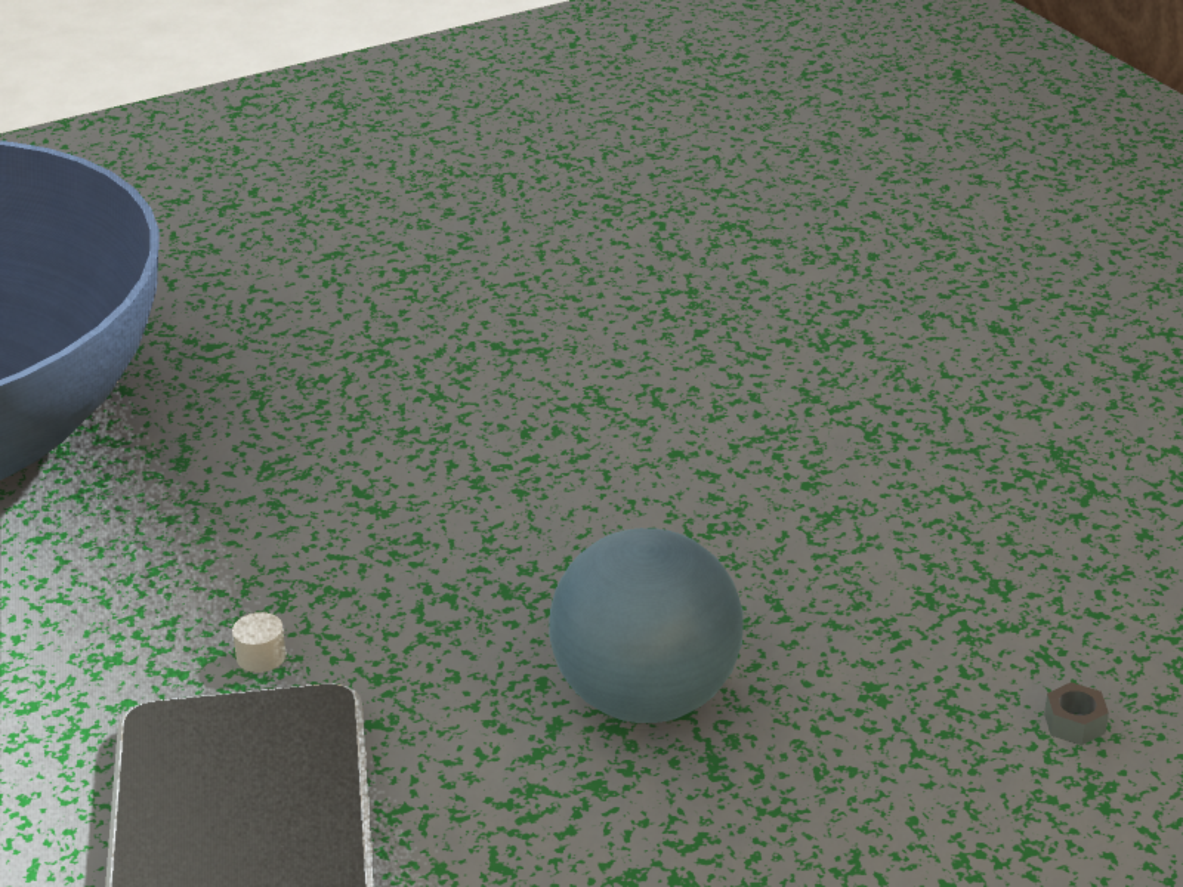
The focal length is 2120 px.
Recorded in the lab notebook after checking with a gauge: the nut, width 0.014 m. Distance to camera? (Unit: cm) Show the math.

True size = 1.4 cm (as stated)
Edge pixels: (1046, 706), (1106, 721)
Size in pixels = √((1106 − 1046)² + (721 − 706)²) = 62 px
Distance from the camera = focal length × true size / size in pixels = 2120 × 1.4 / 62 = 47.9 cm
